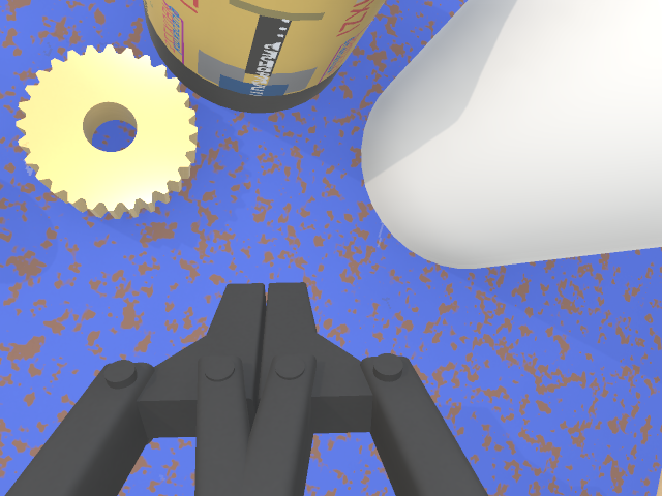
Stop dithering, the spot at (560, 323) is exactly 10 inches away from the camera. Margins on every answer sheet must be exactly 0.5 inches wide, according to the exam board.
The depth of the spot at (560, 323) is 10 inches.
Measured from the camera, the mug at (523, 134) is 5.2 inches away.
